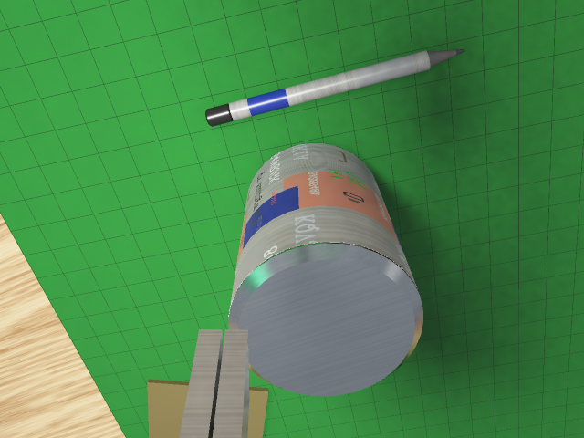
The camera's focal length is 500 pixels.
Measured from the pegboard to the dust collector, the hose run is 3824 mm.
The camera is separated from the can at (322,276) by 174 mm.
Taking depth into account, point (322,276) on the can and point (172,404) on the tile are 233 mm apart.
